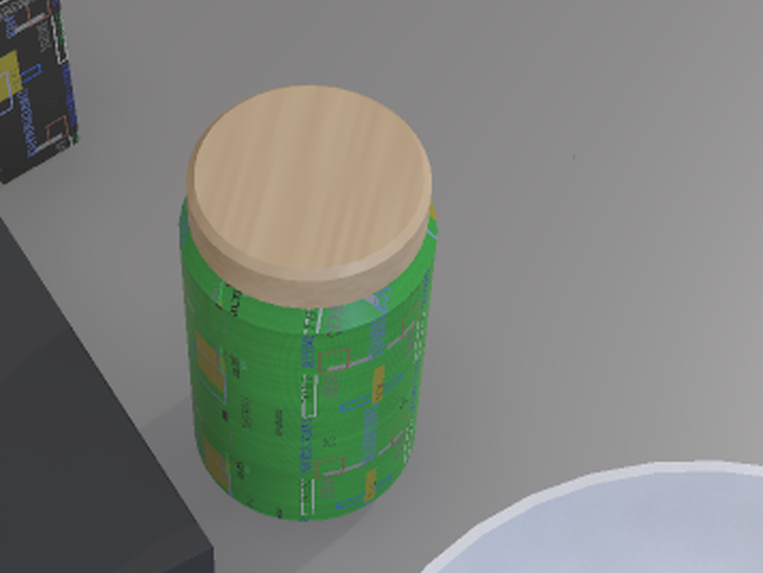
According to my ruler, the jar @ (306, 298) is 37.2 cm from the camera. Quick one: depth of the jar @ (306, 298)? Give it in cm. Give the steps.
Distance ~ 37.2 cm (as stated)
No estimate is needed, so the answer is 37.2 cm.
